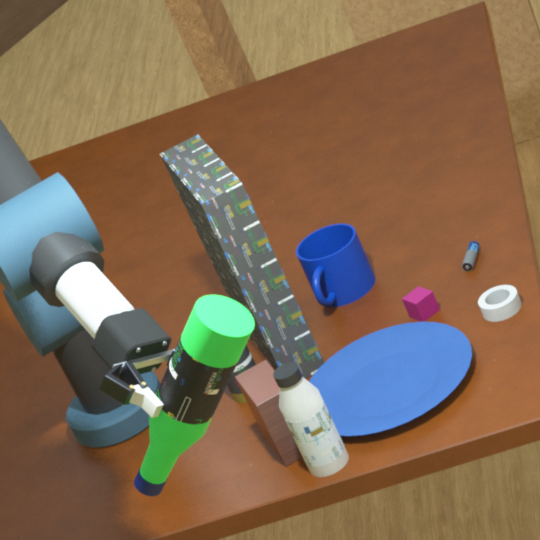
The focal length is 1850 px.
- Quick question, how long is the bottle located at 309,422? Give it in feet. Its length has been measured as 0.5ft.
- You said it's 0.5ft.
